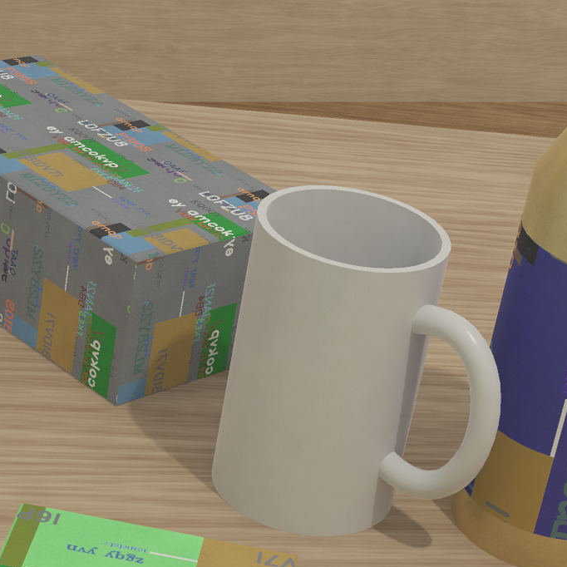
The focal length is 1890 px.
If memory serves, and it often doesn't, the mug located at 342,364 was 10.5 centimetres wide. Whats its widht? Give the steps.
Distance from the camera ≈ 62.4 cm
Endpoints: (233, 345), (499, 391)
Size in the image = √((499 - 233)² + (391 - 345)²) = 270 px
True size = distance from the camera × size in the image / focal length = 62.4 × 270 / 1890 = 8.9 cm
